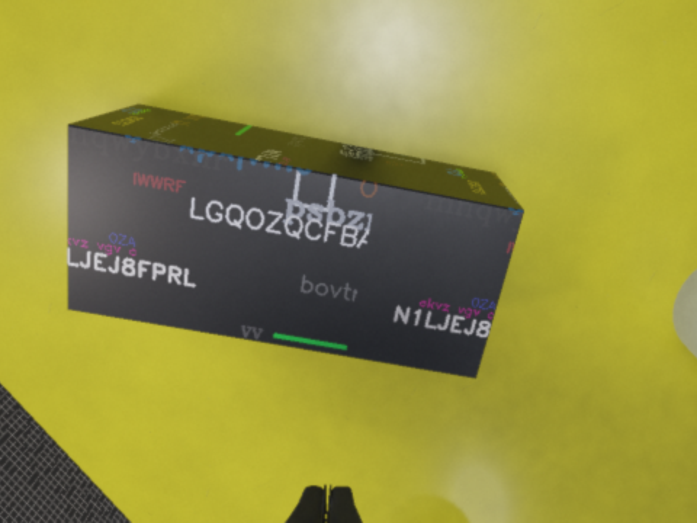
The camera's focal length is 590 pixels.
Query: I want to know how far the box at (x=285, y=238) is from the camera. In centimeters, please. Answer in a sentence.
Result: In camera coordinates, the box at (x=285, y=238) has a depth of 26.4 cm.
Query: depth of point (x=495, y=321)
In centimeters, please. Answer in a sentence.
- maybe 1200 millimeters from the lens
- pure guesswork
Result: Relative to the camera, point (x=495, y=321) sits at a depth of 35.6 cm.
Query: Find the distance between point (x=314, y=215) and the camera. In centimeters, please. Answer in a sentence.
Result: The camera is separated from point (x=314, y=215) by 25.9 cm.
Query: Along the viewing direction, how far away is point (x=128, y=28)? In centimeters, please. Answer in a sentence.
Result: Along the camera's viewing axis, point (x=128, y=28) is 30.9 cm out.
